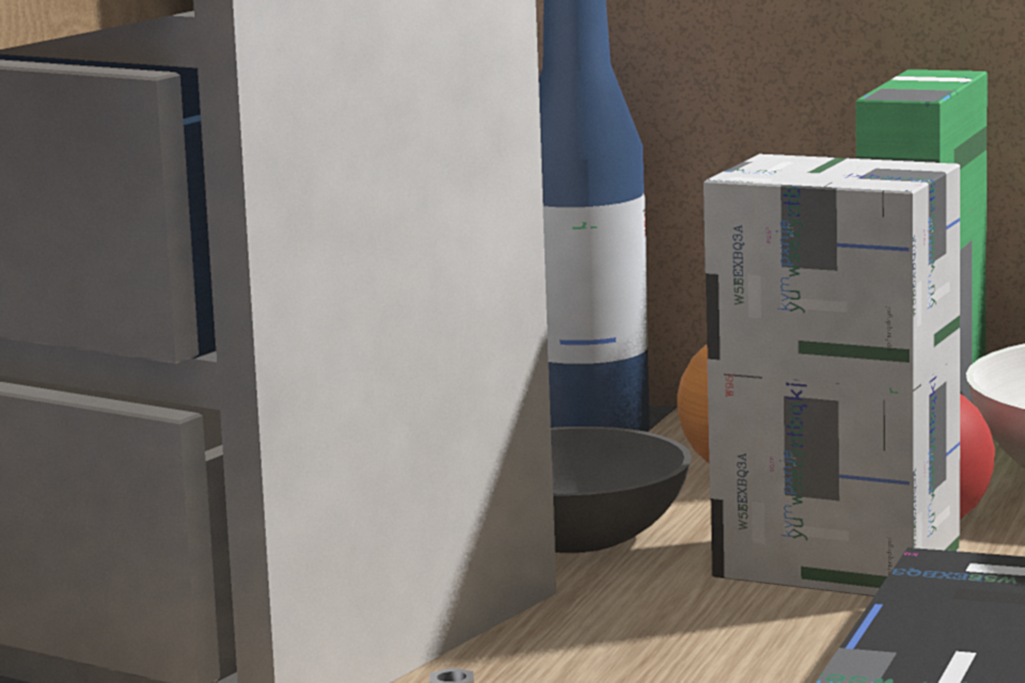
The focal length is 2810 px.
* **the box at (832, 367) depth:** 1097 mm.
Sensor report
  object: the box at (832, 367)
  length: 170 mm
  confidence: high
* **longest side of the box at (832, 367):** 170 mm.
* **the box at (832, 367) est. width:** 100 mm.
